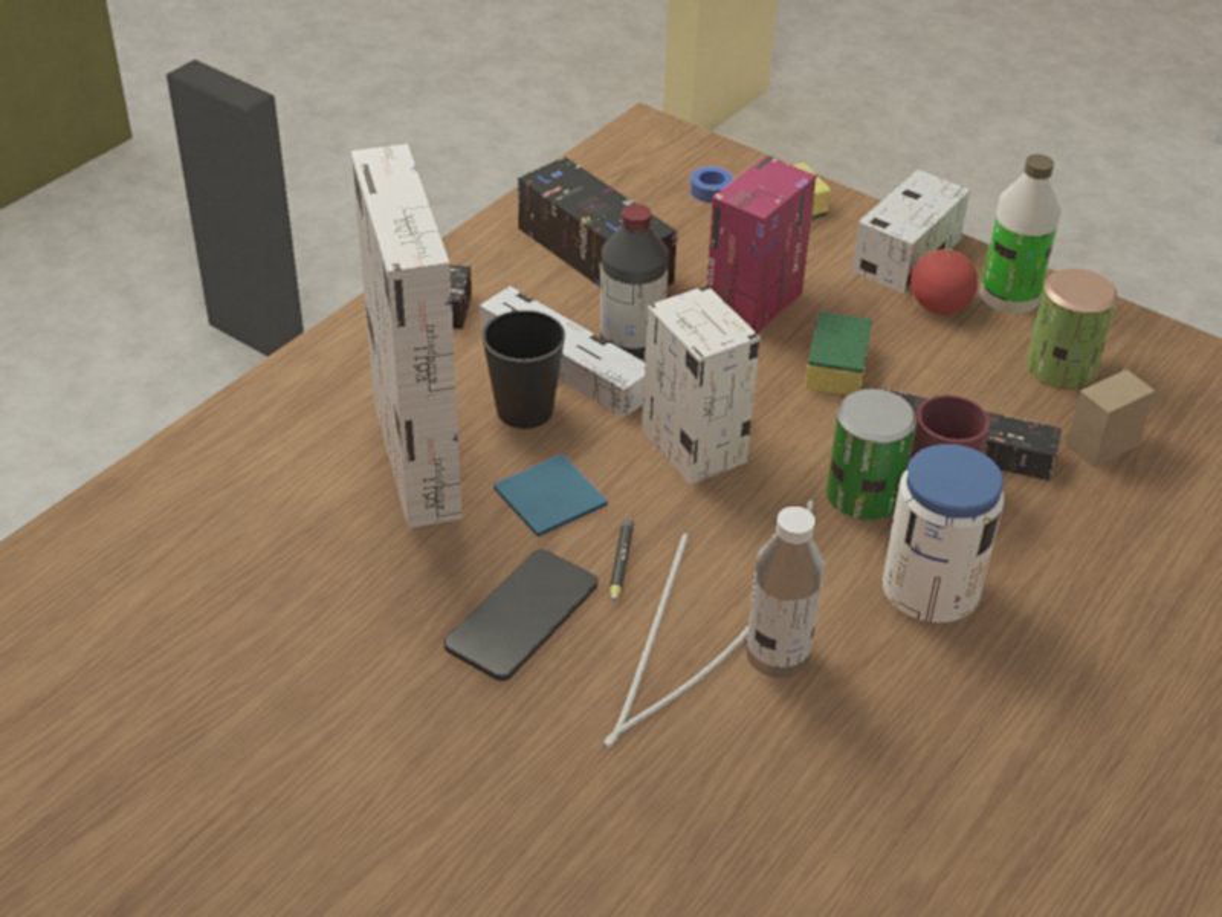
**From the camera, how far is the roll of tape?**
2.06 m, roughly.

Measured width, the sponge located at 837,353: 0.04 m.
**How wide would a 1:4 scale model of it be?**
That comes to 0.01 m.

